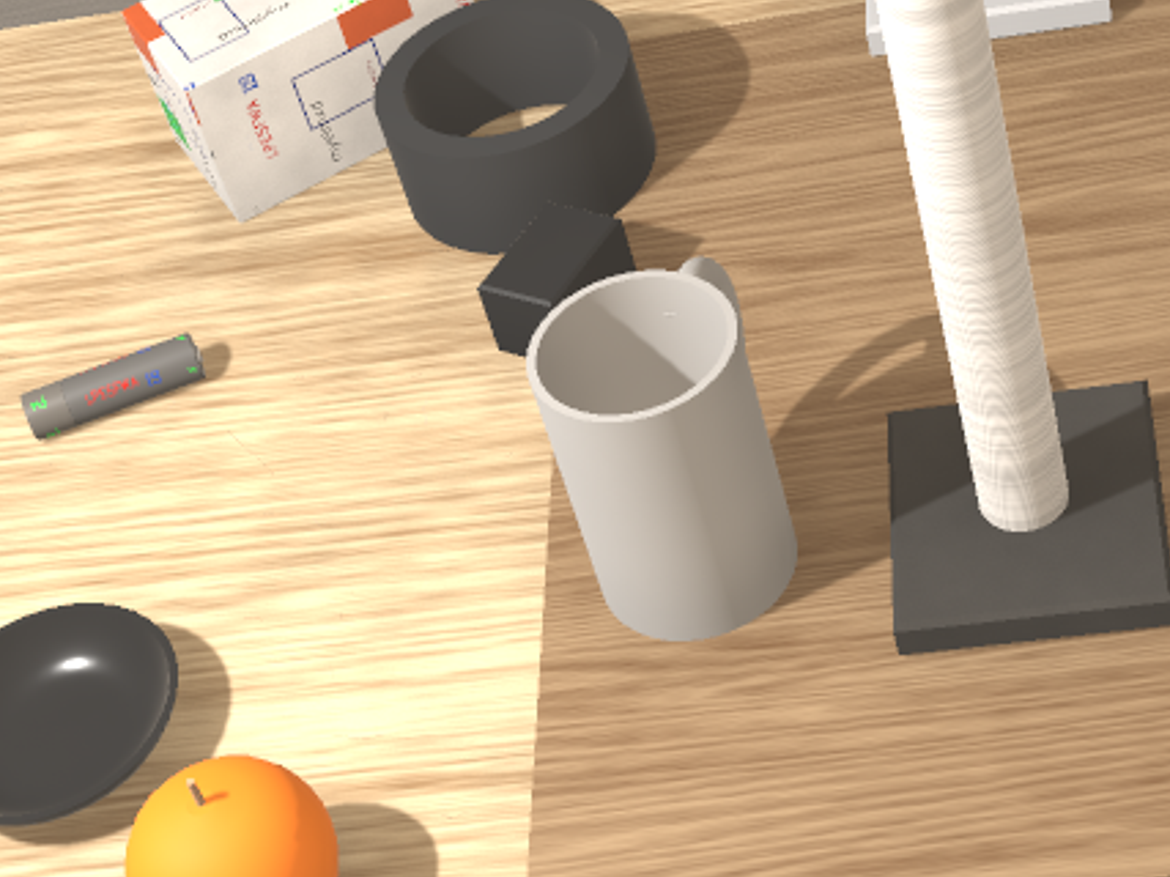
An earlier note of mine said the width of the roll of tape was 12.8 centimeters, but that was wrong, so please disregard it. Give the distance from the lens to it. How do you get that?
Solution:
True span ≈ 9.7 cm
Edges: (392, 161), (638, 75)
Span in the image = √((638 - 392)² + (161 - 75)²) = 261 px
Focal length ≈ 2790 px
Depth = focal length · true span / span in the image = 2790 · 9.7 / 261 = 103.7 cm
